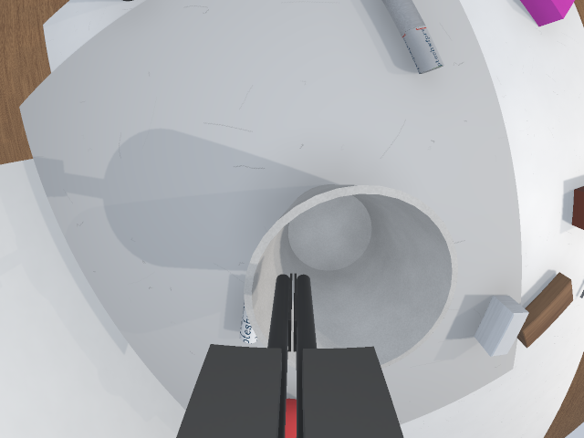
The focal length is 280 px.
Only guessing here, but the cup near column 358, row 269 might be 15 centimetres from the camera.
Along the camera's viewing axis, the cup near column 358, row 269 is 18 centimetres out.
